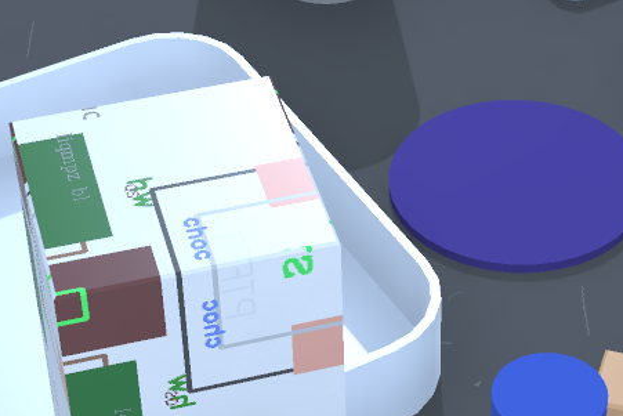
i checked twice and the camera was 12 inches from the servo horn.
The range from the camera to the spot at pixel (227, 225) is 20.6 inches.
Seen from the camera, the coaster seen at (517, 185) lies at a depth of 32.1 inches.
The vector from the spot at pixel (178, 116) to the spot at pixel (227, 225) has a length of 1.8 inches.
